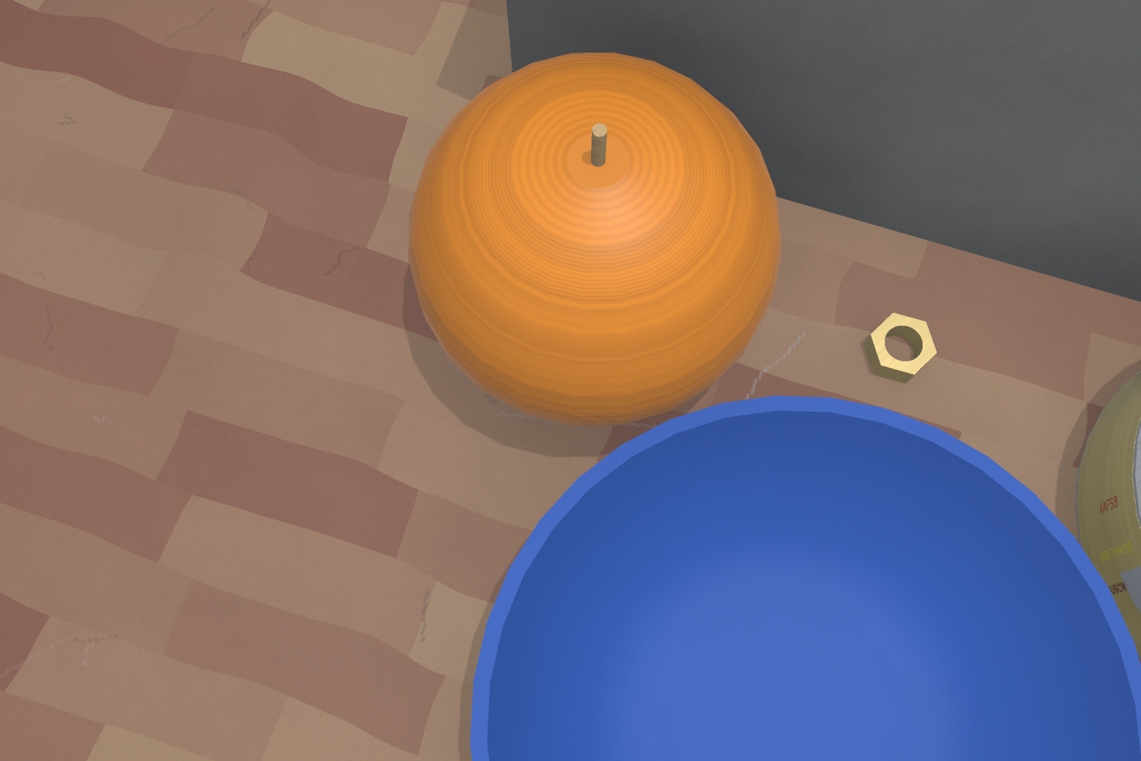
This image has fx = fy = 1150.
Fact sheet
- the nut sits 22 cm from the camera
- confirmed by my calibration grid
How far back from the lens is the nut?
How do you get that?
Distance = 22.0 cm (your figure)
Answer: 22.0 cm
